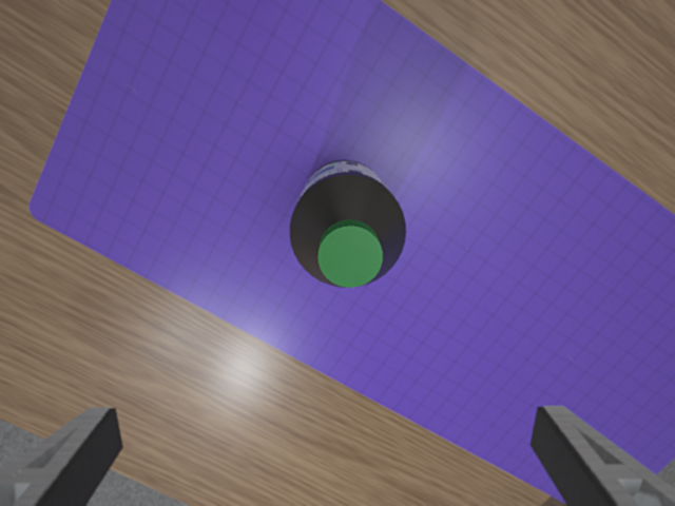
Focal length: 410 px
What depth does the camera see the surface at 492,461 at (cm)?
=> 40.4 centimeters.
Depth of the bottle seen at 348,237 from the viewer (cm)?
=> 18.6 centimeters.
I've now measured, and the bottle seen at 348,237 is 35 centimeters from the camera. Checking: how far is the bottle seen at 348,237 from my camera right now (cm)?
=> 35 centimeters.
